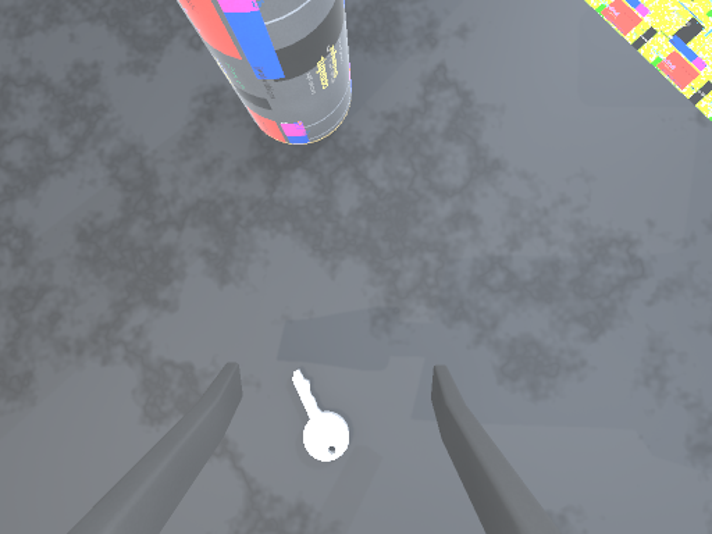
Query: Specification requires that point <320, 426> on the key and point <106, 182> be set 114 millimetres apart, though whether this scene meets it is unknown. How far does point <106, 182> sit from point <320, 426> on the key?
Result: 165 millimetres
